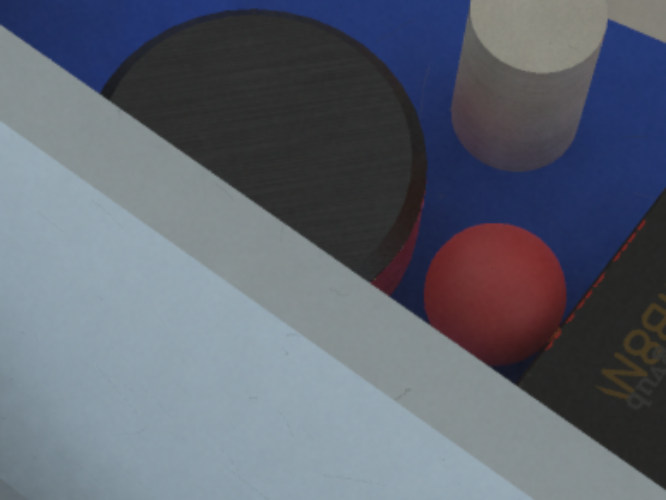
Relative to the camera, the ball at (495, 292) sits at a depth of 62 cm.
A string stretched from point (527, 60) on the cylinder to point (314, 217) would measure 6 cm.
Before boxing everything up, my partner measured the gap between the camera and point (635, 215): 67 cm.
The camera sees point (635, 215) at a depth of 67 cm.
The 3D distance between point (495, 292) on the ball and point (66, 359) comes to 14 cm.
